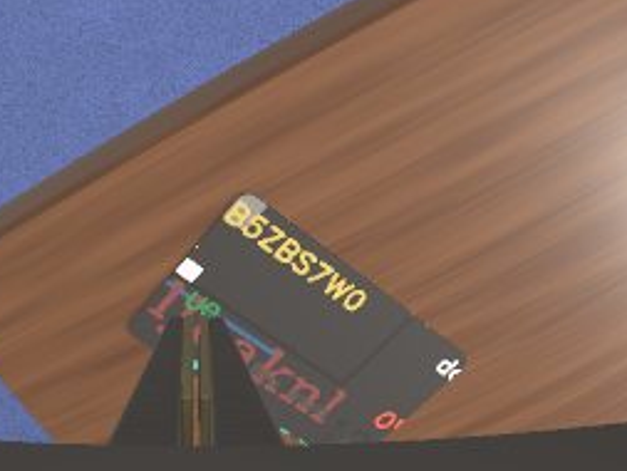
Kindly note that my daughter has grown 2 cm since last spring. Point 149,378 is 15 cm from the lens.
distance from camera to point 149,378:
15 cm
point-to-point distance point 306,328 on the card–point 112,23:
101 cm
